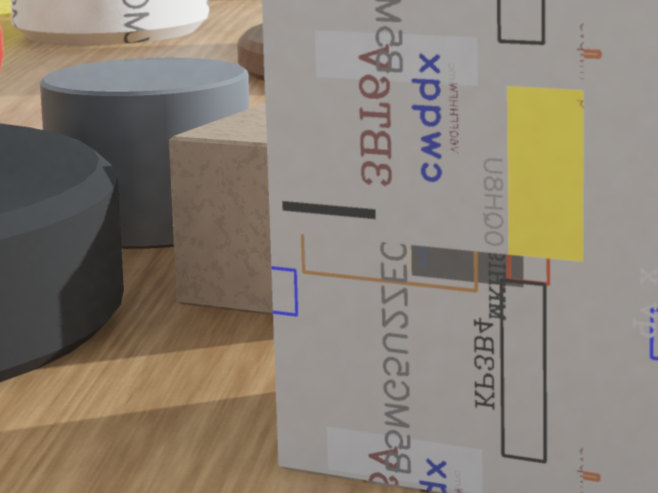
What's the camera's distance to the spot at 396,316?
346 millimetres.
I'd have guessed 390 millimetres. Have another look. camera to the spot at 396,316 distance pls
346 millimetres.
